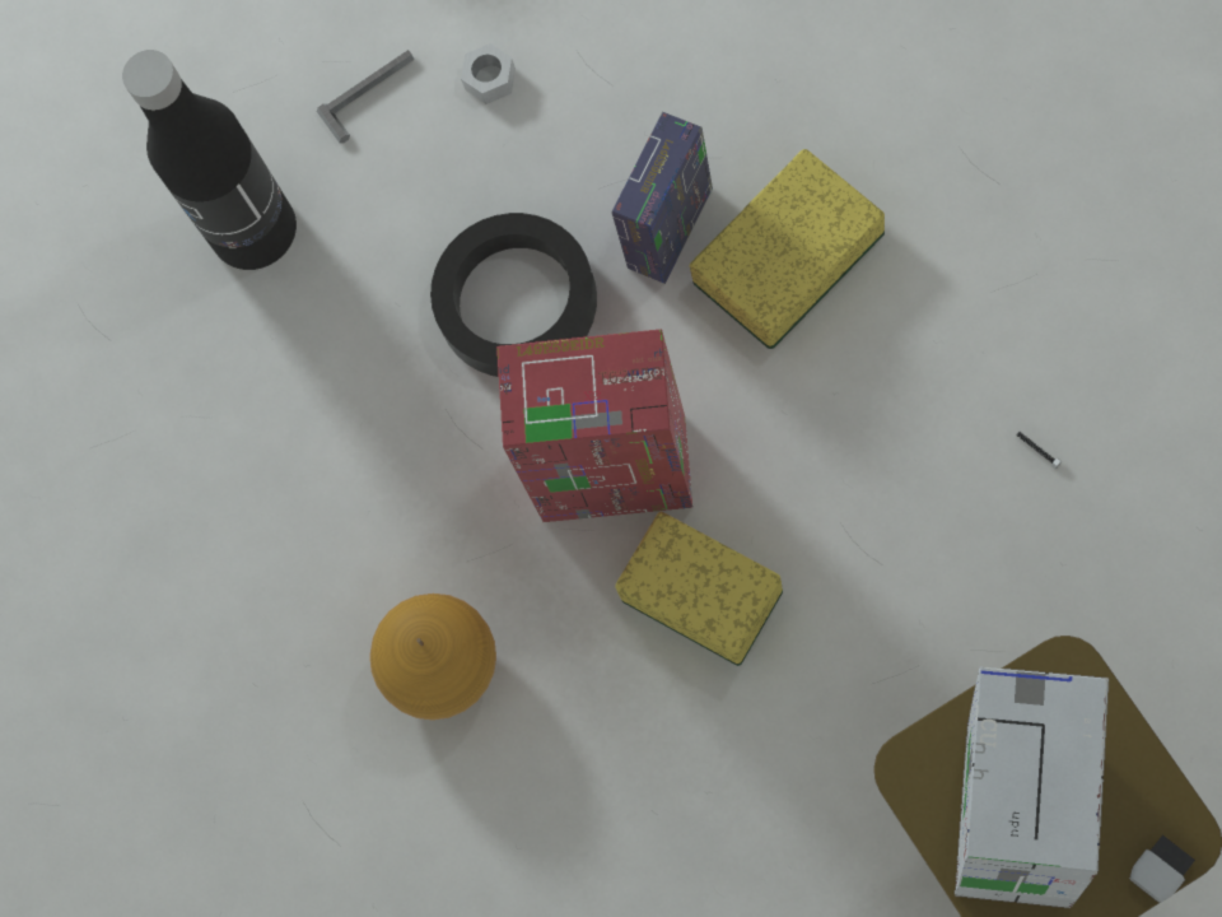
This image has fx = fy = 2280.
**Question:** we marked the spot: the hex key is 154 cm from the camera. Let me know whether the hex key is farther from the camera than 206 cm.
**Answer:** no

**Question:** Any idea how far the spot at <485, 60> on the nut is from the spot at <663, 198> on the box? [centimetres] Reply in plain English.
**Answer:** In the real scene, the spot at <485, 60> on the nut and the spot at <663, 198> on the box are separated by 21 cm, point to point.

